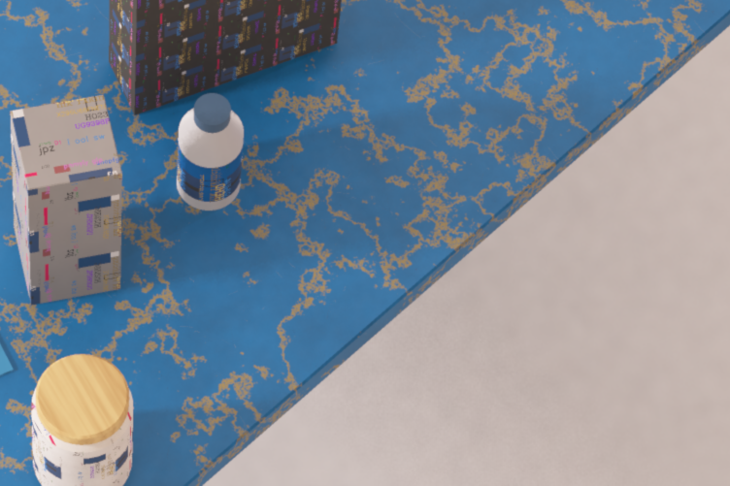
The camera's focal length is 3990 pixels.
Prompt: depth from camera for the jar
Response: The jar sits about 3.08 metres away.

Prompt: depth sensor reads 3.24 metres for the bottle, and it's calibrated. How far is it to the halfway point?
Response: Going by the figure you gave, it's 1.62 metres.

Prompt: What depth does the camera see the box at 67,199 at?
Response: Depth: 3.13 metres.

